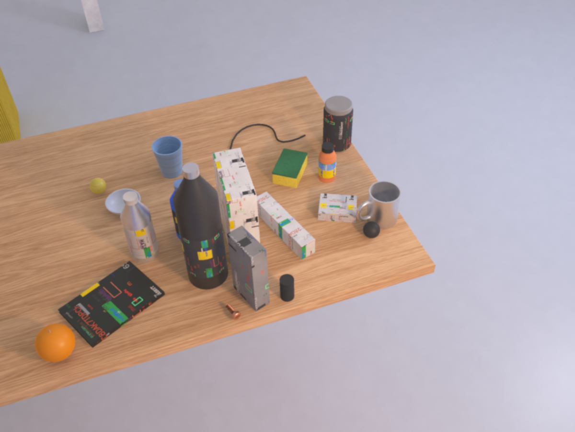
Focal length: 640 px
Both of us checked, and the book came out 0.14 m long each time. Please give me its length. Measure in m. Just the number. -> 0.14
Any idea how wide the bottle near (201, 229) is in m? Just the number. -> 0.06
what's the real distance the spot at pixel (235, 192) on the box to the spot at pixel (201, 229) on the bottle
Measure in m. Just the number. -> 0.08
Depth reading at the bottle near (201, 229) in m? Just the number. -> 0.95
